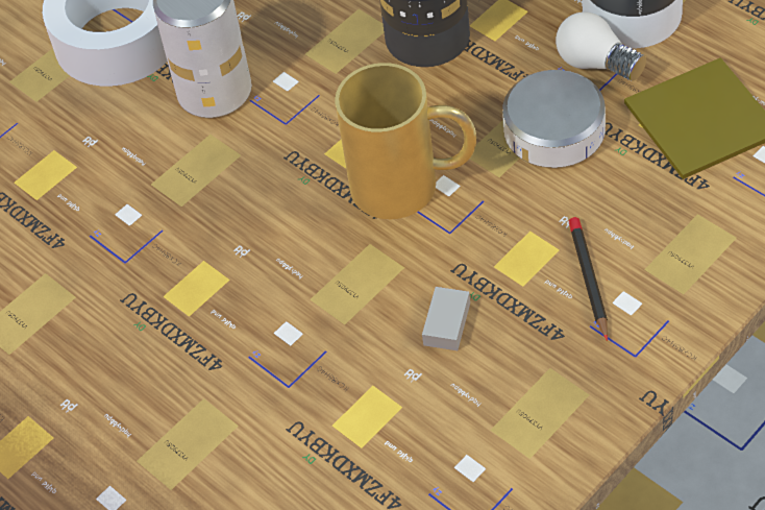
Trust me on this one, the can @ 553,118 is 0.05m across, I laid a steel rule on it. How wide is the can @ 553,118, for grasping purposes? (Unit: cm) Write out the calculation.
Real span ≈ 5.0 cm, as given
So the width is 5.0 cm.
